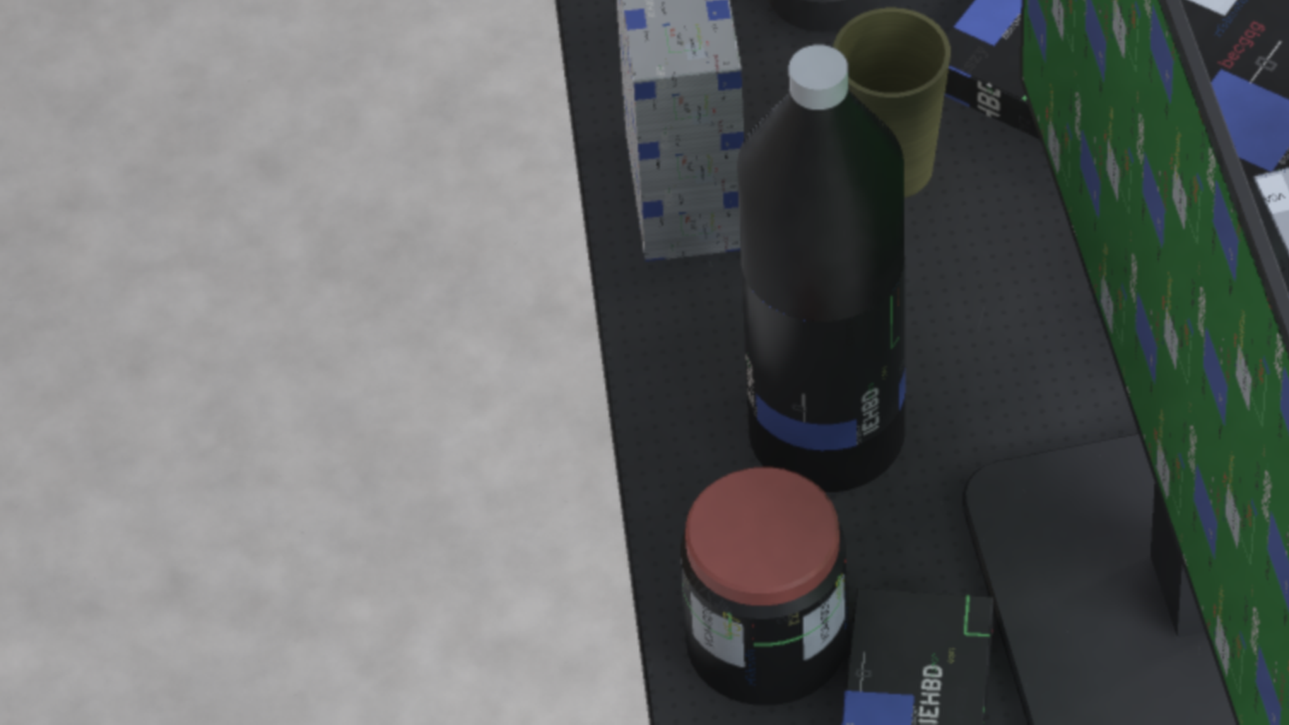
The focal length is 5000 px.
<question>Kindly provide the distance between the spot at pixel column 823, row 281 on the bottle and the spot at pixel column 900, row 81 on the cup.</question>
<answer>~0.3 m.</answer>
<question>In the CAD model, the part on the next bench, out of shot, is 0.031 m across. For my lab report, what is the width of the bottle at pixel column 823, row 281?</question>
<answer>~0.09 m.</answer>
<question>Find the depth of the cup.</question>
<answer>~2.9 m.</answer>
